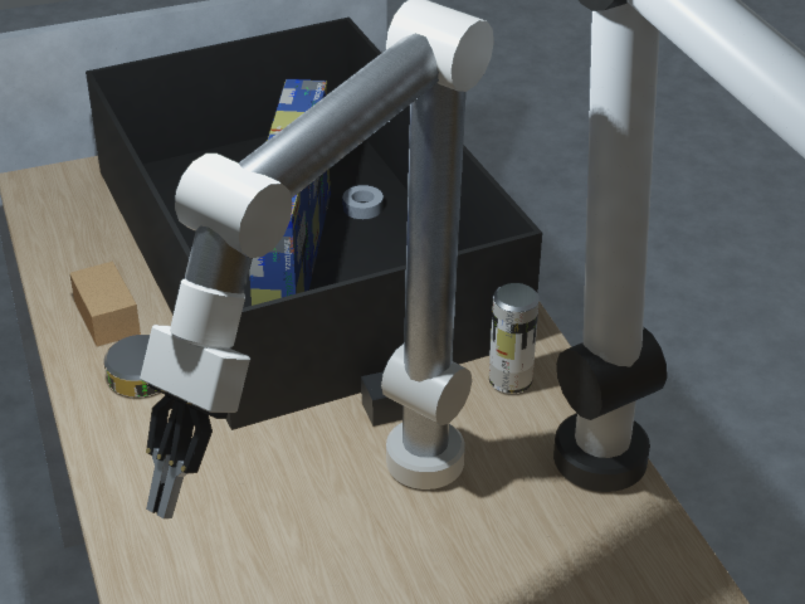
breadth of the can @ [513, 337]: 0.05 m.
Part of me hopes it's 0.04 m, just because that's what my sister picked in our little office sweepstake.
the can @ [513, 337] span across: 0.05 m.
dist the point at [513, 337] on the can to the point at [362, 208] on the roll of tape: 0.41 m.
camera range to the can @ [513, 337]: 1.68 m.
